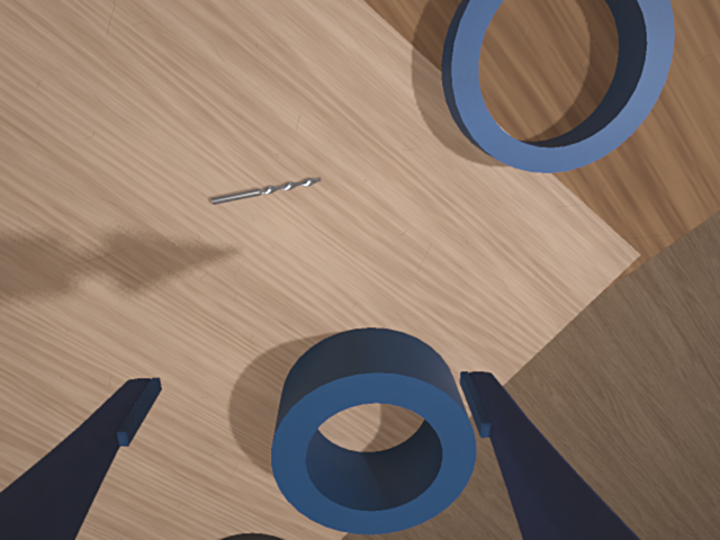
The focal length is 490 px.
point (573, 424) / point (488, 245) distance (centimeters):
138.6
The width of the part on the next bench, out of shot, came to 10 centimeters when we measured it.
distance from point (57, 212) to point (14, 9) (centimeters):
9.6
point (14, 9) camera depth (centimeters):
22.5
